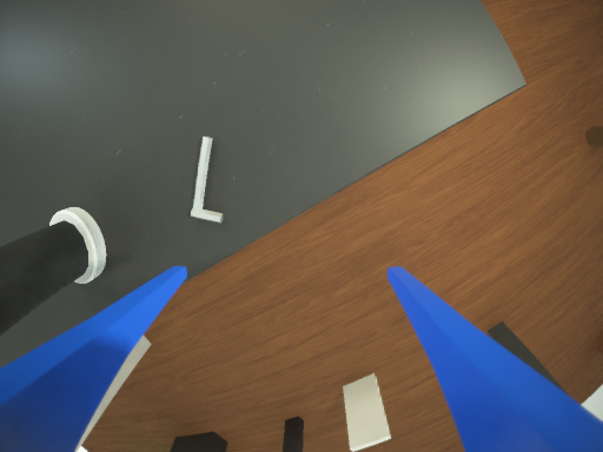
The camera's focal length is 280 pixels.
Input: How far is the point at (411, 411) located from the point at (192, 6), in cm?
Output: From the point at (411, 411) to the point at (192, 6) it is 218.8 cm.
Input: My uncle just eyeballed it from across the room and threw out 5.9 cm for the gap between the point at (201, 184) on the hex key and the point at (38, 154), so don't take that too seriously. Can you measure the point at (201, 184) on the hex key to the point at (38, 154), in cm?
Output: Going straight from the point at (201, 184) on the hex key to the point at (38, 154) covers 25 cm.
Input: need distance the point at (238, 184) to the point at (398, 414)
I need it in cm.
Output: The straight-line distance between the point at (238, 184) and the point at (398, 414) is 201.1 cm.
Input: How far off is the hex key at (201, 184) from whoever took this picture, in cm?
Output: The hex key at (201, 184) is at a depth of 23.1 cm.
